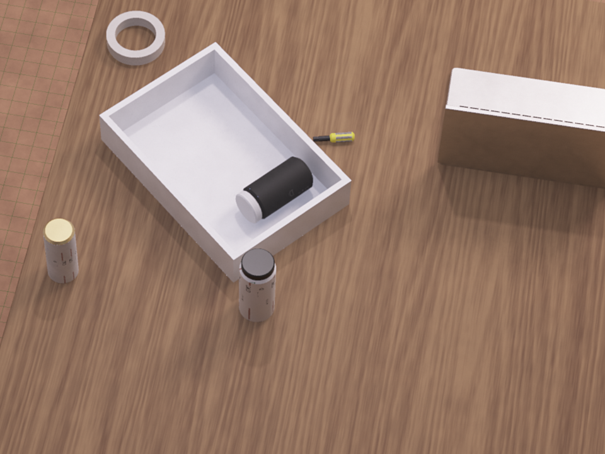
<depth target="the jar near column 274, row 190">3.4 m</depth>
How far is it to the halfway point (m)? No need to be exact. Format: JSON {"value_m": 1.7}
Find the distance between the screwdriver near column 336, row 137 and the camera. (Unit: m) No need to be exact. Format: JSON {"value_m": 3.5}
